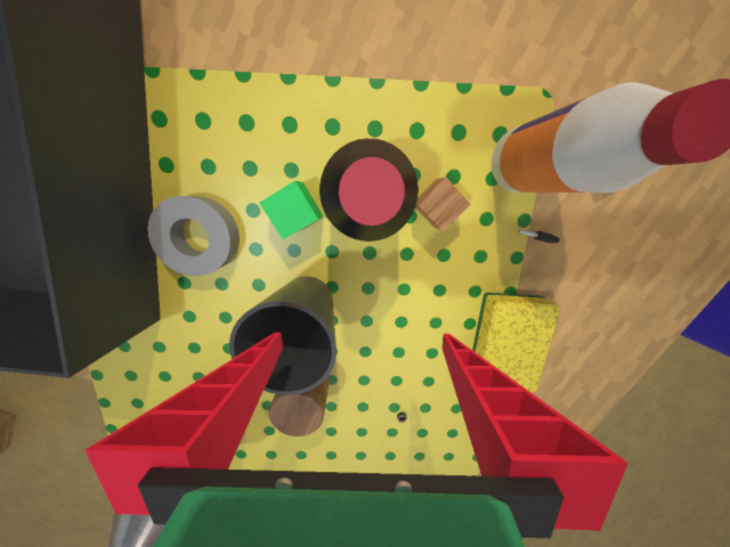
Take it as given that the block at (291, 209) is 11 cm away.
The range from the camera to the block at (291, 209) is 11 cm.
